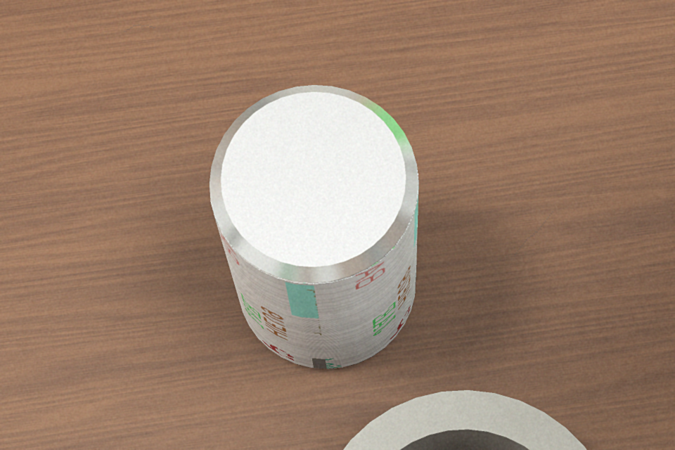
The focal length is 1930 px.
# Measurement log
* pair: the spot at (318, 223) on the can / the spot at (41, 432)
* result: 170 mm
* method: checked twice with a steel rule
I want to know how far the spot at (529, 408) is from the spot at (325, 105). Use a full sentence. Between the spot at (529, 408) and the spot at (325, 105), the distance is 132 mm.
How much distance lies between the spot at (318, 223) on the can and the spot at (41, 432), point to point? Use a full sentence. Going straight from the spot at (318, 223) on the can to the spot at (41, 432) covers 170 mm.
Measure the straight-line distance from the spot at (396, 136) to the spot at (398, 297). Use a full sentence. The Euclidean distance from the spot at (396, 136) to the spot at (398, 297) measures 77 mm.
